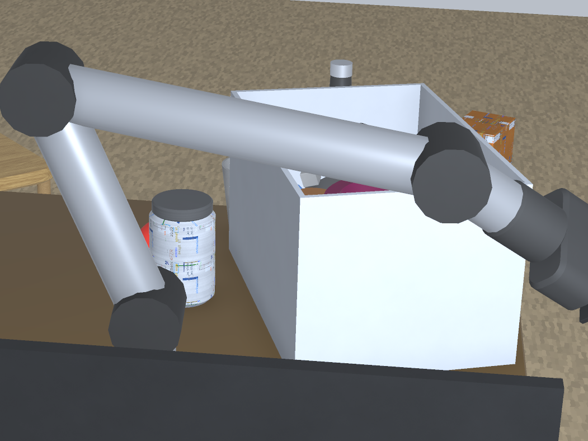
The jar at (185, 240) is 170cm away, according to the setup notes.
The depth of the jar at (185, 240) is 170cm.
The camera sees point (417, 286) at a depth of 156cm.
